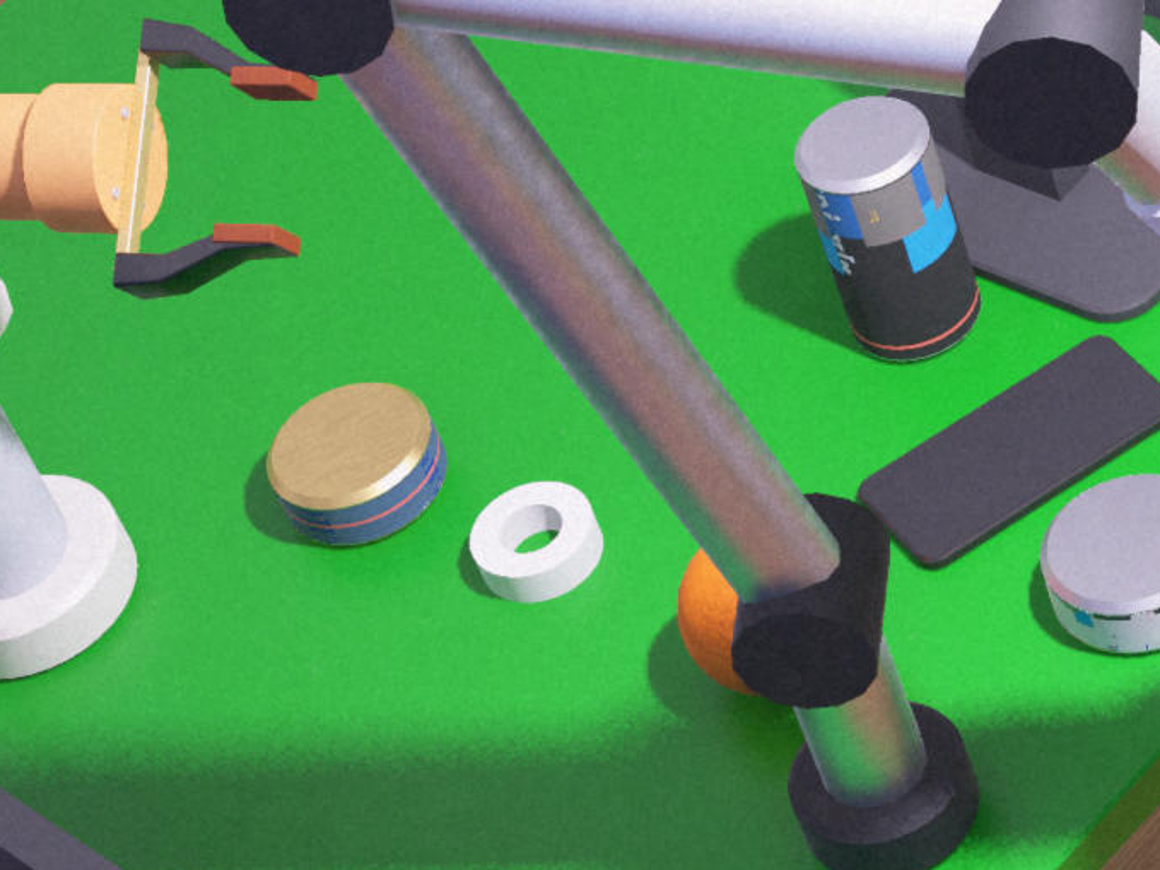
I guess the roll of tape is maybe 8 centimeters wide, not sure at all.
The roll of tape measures 6 centimeters across.
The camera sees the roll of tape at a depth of 196 centimeters.
